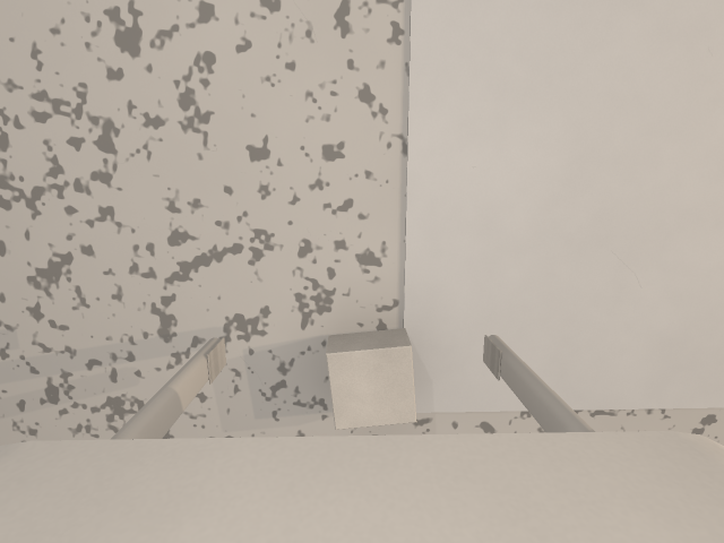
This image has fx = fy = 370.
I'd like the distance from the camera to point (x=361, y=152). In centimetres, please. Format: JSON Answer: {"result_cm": 18.8}
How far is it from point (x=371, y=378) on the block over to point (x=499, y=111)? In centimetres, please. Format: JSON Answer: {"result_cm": 15}
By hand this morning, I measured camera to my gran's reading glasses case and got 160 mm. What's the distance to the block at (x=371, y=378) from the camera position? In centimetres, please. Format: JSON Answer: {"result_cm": 18.8}
